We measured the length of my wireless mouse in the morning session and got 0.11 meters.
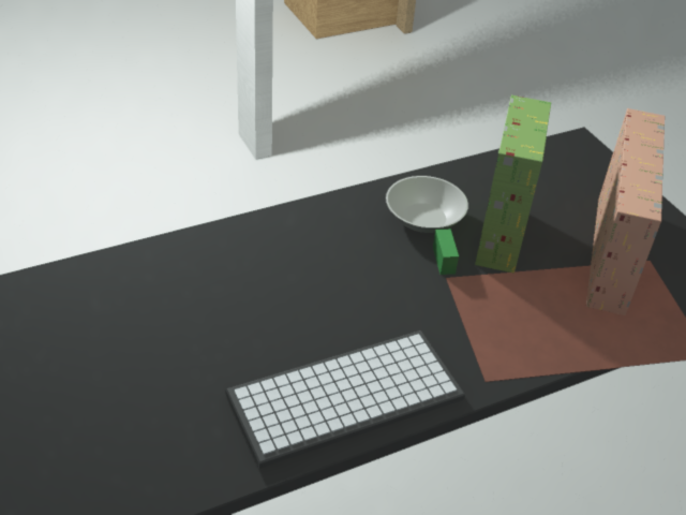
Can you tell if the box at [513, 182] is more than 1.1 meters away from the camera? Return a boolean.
True
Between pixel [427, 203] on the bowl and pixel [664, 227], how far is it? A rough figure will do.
It comes to 0.4 meters.
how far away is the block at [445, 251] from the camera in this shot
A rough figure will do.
1.4 meters.
